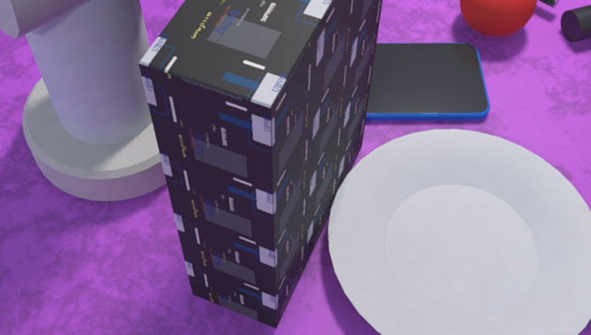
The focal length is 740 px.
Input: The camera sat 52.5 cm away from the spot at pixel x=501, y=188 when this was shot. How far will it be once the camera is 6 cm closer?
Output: 46.5 cm
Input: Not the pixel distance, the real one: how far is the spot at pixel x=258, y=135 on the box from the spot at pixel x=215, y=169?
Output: 4.4 cm
